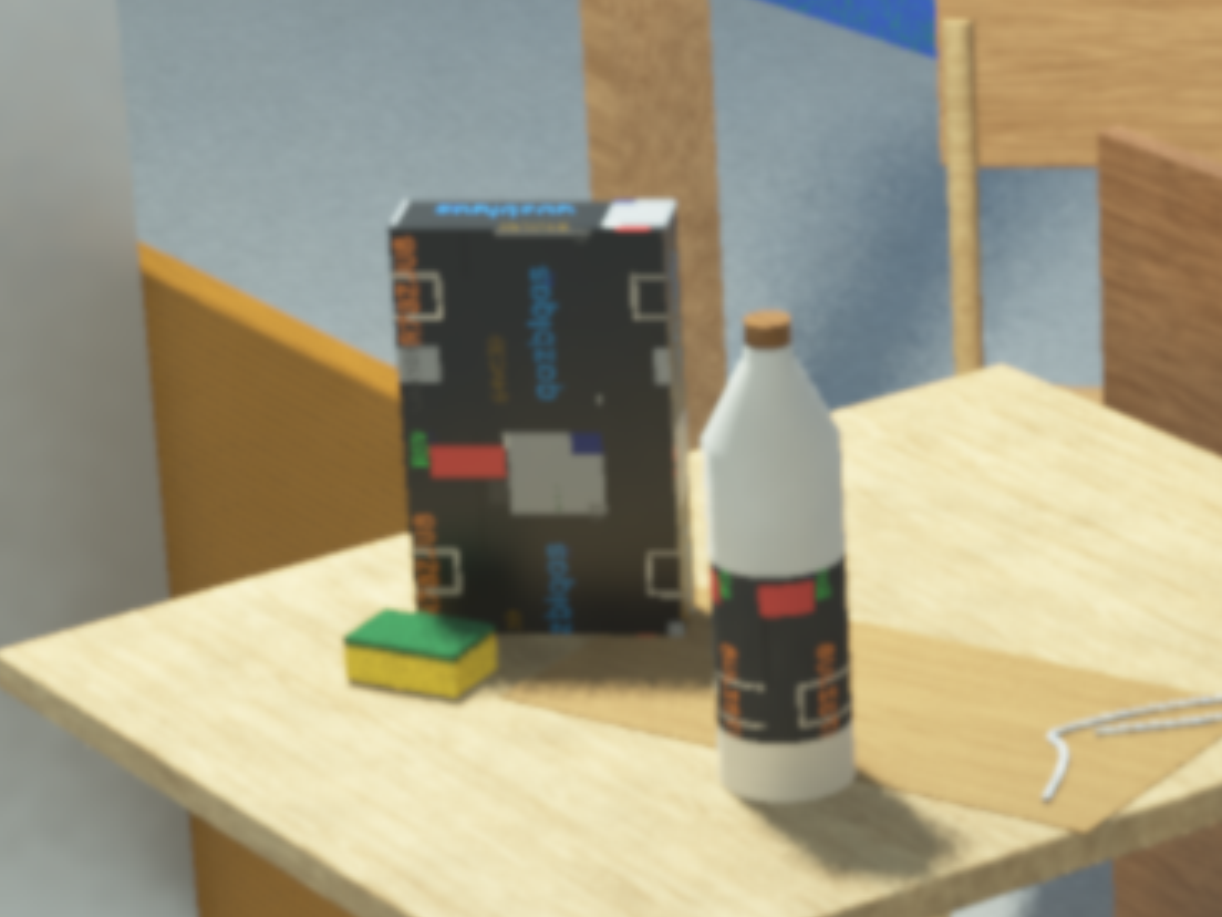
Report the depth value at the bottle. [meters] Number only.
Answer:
3.73
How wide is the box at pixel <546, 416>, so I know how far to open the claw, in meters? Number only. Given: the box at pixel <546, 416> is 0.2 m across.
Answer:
0.2
